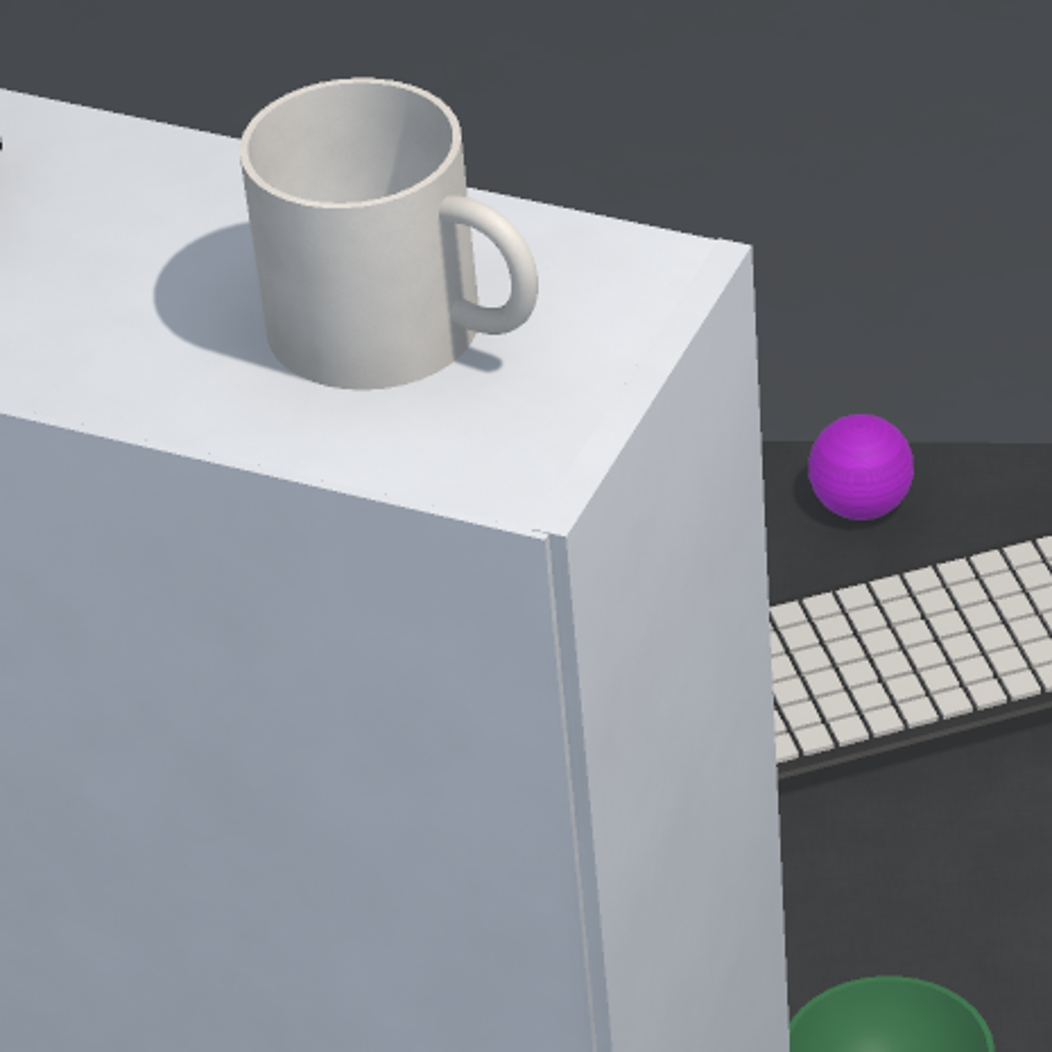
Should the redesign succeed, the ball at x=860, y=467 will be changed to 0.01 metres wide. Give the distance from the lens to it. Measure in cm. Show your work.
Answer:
Physical size ≈ 5.6 cm
Edges: (808, 467), (912, 467)
Size in pixels = 912 - 808 = 104 px
Focal length ≈ 4320 px
Depth = focal length × physical size / size in pixels = 4320 × 5.6 / 104 = 232.6 cm
